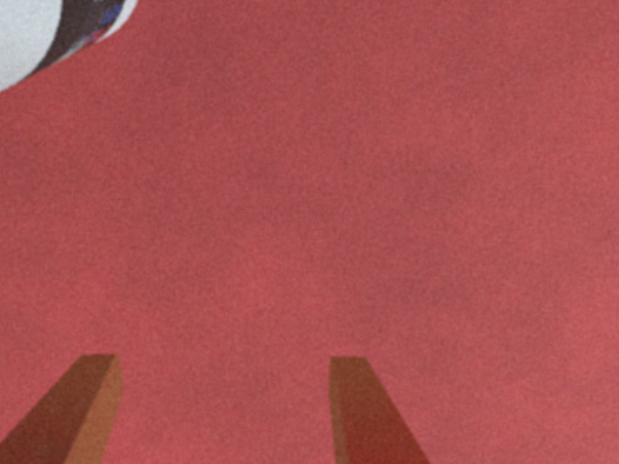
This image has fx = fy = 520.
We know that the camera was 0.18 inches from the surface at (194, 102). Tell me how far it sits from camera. Roughly 6.2 inches. The 0.18 inches figure must have the wrong number or unit.
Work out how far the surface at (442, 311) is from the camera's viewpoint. 7.8 inches
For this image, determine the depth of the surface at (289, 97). 6.3 inches
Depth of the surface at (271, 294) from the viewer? 7.5 inches
